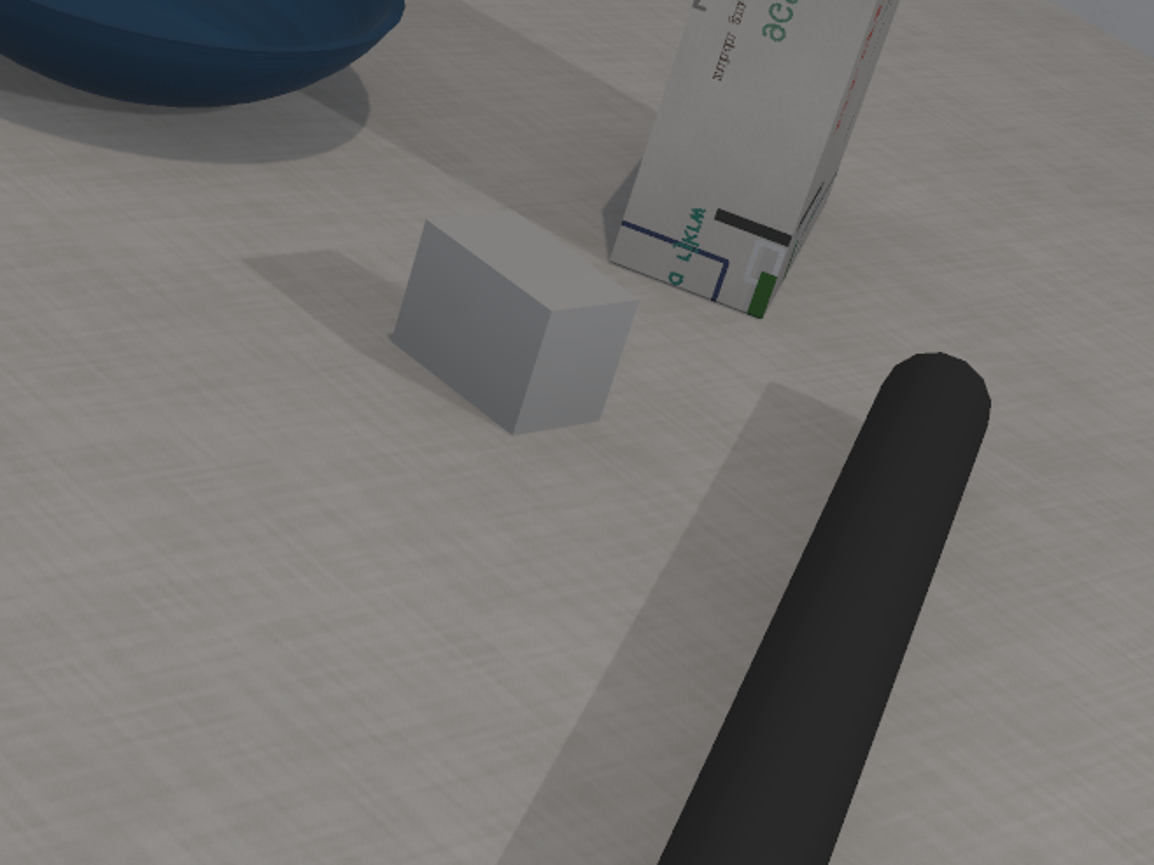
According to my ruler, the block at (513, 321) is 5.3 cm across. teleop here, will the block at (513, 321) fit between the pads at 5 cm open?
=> no
